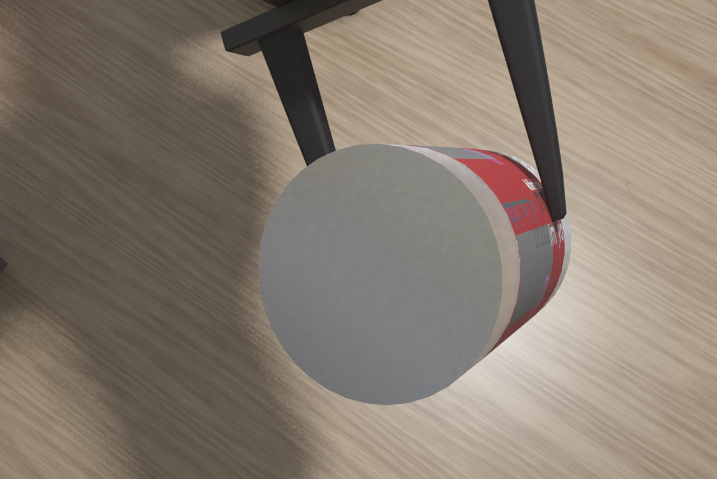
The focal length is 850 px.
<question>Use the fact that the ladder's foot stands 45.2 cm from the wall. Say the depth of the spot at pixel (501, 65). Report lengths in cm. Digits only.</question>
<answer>51.3</answer>
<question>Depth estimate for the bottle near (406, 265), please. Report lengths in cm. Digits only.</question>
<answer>16.1</answer>
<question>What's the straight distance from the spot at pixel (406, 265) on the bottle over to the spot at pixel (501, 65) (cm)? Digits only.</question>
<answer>37.7</answer>
